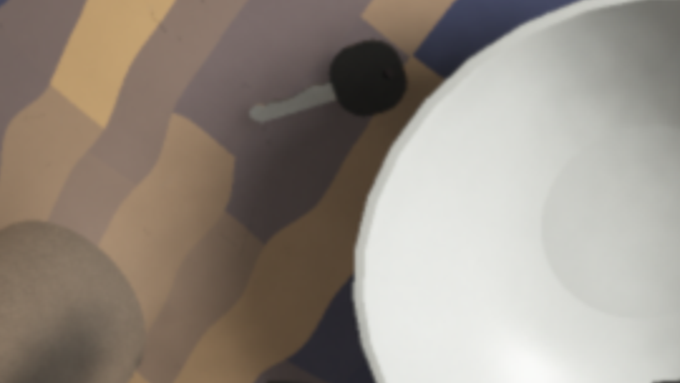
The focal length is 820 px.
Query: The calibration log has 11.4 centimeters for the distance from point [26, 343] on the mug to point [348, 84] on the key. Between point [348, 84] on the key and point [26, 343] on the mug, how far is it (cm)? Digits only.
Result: 11.4
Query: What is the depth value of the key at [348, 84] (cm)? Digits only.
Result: 22
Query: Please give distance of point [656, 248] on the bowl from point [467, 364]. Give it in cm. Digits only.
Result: 6.3
